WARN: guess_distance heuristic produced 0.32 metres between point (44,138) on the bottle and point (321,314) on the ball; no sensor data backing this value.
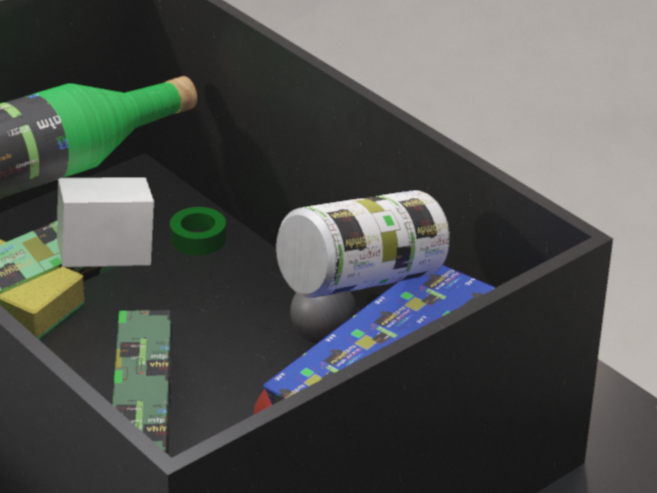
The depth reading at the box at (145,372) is 1.48 metres.
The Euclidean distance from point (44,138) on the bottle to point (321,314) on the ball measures 0.28 metres.
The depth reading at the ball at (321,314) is 1.54 metres.
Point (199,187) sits 1.76 metres from the camera.
